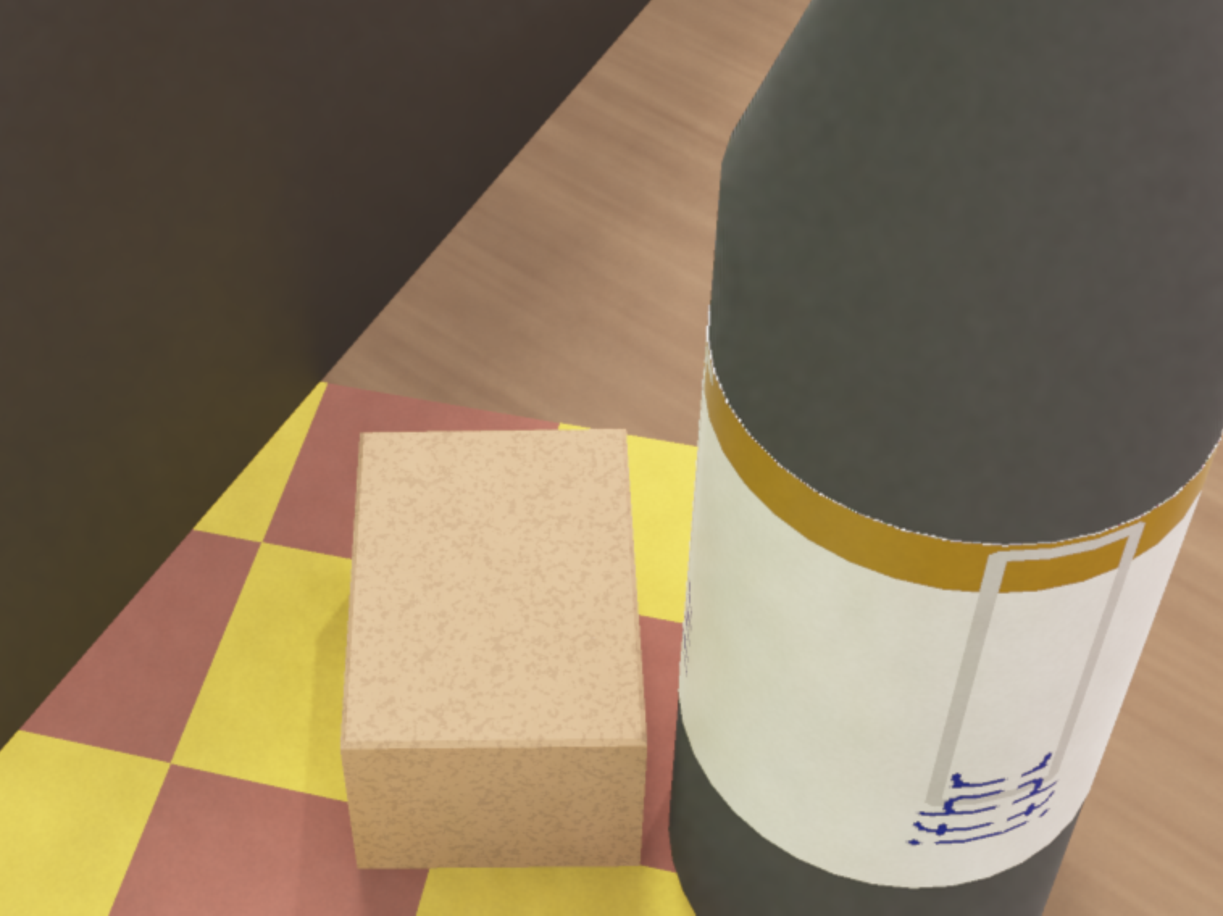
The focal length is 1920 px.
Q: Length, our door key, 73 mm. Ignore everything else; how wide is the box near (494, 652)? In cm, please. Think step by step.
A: Distance from the camera ≈ 29.0 cm
Endpoints: (348, 650), (640, 647)
Apparent span = sqrt((640 - 348)^2 + (650 - 647)^2) = 292 px
Actual span = distance from the camera * apparent span / focal length = 29.0 * 292 / 1920 = 4.4 cm
